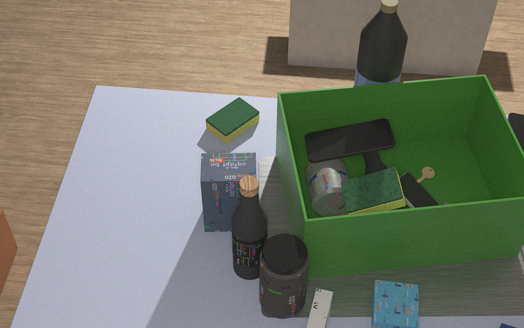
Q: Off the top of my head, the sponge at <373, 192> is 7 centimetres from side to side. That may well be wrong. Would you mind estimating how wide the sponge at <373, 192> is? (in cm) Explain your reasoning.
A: Distance ≈ 126.9 cm
Opposite edges: (367, 174), (377, 211)
Apparent size = √((377 − 367)² + (211 − 174)²) = 38 px
Focal length ≈ 750 px
Real size = distance × apparent size ÷ focal length = 126.9 × 38 ÷ 750 = 6.4 cm
